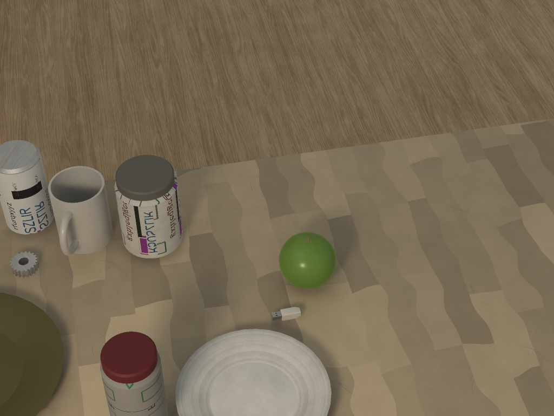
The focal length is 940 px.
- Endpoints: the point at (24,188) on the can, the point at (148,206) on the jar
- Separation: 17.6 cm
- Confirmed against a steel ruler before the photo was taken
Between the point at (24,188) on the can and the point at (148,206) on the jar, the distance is 17.6 cm.
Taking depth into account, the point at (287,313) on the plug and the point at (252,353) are 7.2 cm apart.
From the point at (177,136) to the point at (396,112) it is 65.2 cm.
